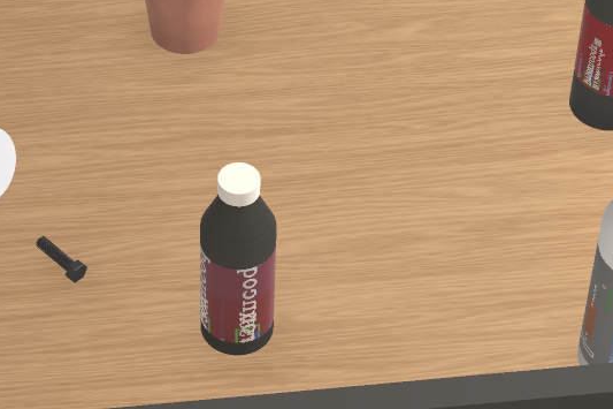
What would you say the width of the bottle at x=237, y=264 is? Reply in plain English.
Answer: Edge to edge, the bottle at x=237, y=264 spans 0.05 metres.
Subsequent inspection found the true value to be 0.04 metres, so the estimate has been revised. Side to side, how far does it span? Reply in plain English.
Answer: The width across the bottle at x=237, y=264 works out to 0.04 metres.
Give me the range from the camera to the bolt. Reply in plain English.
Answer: The range from the camera to the bolt is 1.3 metres.
